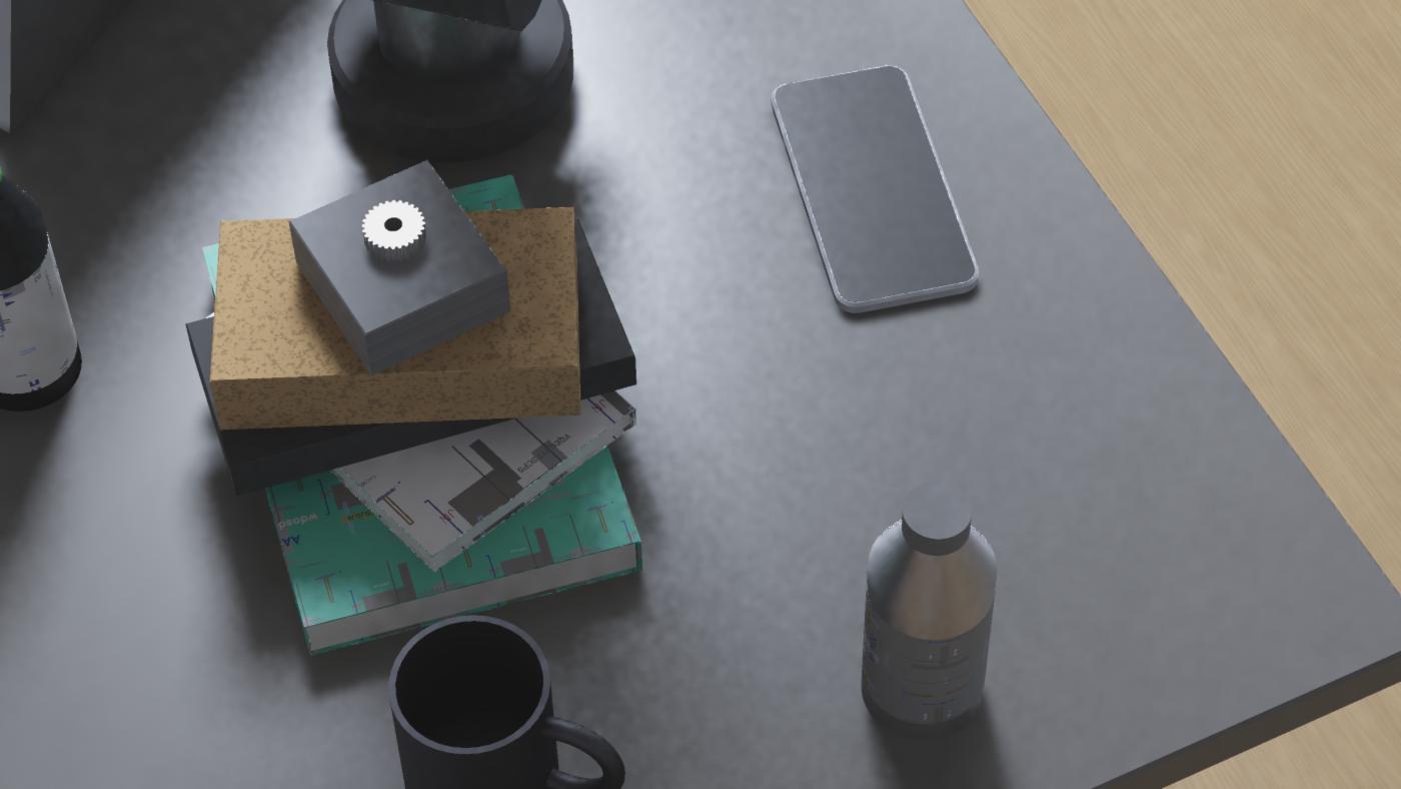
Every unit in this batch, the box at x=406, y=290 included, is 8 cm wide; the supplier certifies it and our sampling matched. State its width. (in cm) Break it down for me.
True size = 8.0 cm (as stated)
So the width is 8.0 cm.
